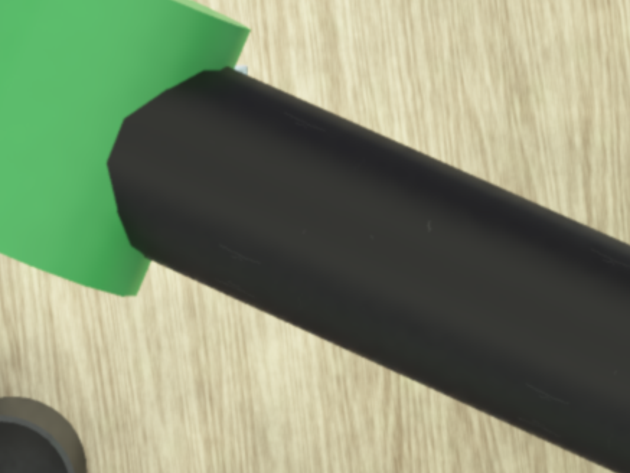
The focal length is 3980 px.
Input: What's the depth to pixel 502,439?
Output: It's about 2.03 m away.
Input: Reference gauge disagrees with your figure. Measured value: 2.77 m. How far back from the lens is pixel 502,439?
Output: It's 2.77 m away.
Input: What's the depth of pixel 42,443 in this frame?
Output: The camera is 2.77 m from pixel 42,443.
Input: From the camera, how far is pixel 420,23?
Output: That's 2.75 m.
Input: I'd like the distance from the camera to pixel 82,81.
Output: The camera is 1.85 m from pixel 82,81.
